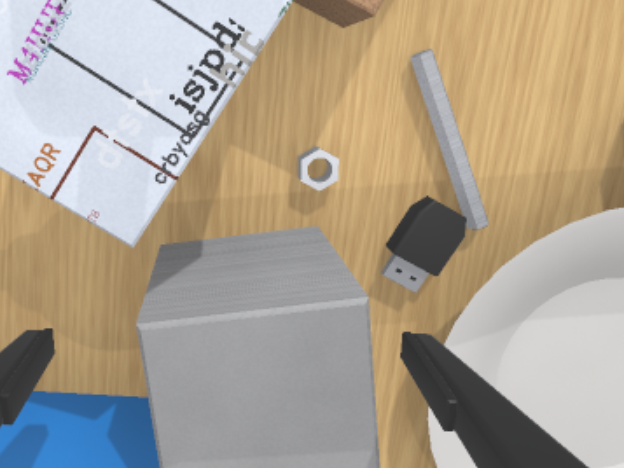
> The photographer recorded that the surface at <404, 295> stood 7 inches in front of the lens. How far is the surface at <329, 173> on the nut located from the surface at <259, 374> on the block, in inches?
About 3 inches.
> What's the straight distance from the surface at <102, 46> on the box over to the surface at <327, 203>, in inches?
About 4 inches.
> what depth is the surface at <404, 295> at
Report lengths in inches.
7 inches.
